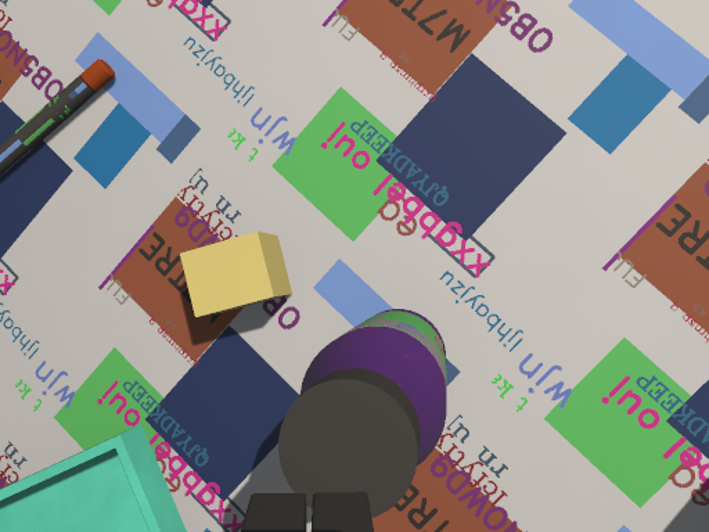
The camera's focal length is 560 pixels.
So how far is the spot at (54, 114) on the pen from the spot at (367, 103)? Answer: 150 millimeters
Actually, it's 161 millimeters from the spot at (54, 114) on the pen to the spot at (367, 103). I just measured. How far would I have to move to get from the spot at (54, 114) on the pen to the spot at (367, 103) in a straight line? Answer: 161 millimeters
